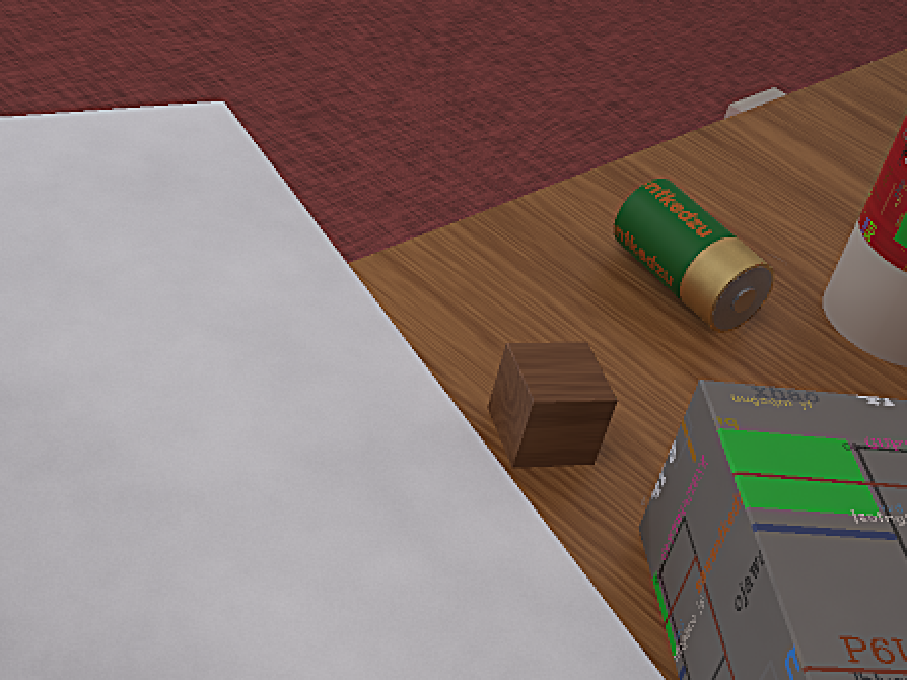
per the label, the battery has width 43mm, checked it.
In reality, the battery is 43mm wide.
